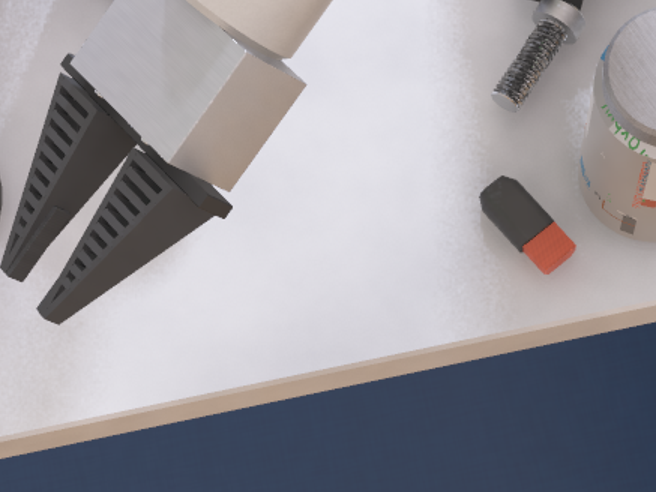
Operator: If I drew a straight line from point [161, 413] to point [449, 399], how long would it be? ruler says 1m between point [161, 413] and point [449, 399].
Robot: 1m
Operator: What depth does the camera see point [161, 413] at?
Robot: Around 1.61m
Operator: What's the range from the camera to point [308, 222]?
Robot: Around 1.64m
